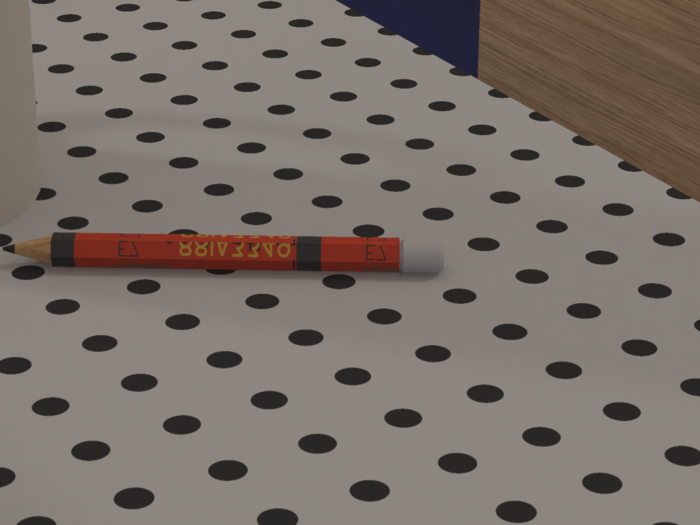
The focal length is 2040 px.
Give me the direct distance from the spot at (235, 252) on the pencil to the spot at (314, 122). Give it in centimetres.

10.2 cm

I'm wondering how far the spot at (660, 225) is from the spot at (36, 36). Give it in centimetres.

23.2 cm

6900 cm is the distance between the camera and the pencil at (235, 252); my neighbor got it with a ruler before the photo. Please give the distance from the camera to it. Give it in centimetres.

About 50.3 cm, going by the photo. Is 6900 cm a typo?

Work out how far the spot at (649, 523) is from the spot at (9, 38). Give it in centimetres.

21.2 cm

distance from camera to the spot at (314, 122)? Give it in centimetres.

59.6 cm

